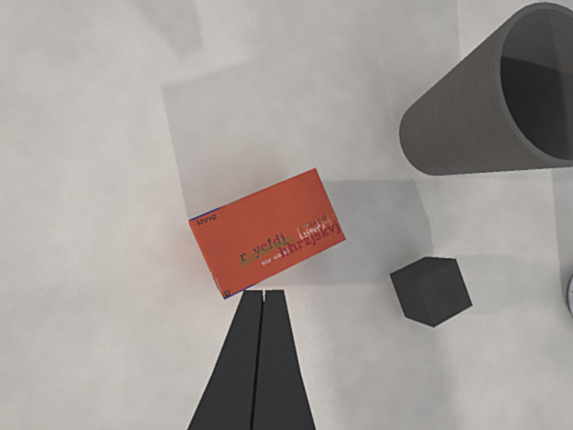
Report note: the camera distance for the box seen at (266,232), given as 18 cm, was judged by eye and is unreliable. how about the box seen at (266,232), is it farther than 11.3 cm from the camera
yes
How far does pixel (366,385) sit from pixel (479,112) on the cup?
about 15.8 cm
